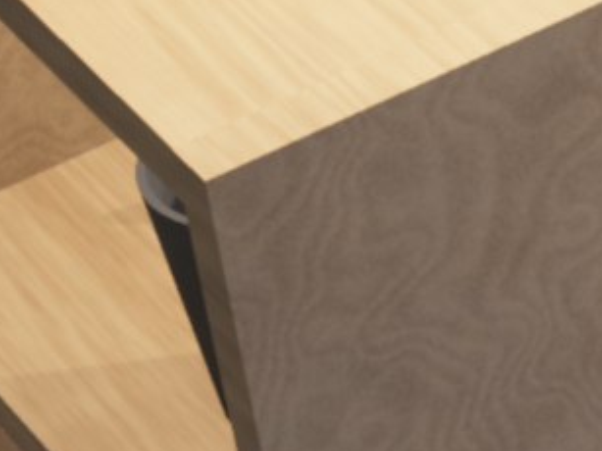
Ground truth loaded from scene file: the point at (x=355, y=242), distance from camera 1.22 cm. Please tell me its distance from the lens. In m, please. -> That 1.22 cm doesn't fit this picture. I'd estimate 1.22 meters.
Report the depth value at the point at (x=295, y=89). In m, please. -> 1.22 meters
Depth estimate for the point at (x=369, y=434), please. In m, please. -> 1.26 meters
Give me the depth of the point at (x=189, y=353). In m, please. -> 1.47 meters
